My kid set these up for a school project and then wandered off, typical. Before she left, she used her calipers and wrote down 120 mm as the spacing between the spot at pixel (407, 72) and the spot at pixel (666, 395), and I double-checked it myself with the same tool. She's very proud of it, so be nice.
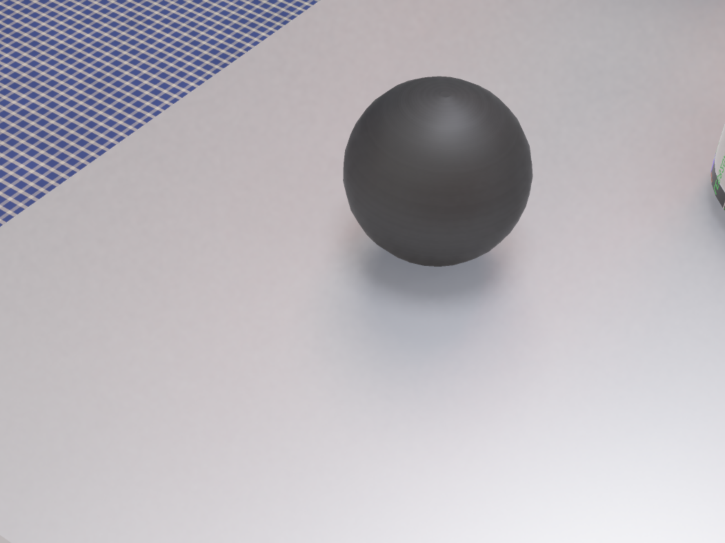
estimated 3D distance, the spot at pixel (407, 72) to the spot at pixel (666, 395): 120 mm
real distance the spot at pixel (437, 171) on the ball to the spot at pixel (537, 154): 65 mm
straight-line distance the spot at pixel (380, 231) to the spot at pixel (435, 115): 27 mm
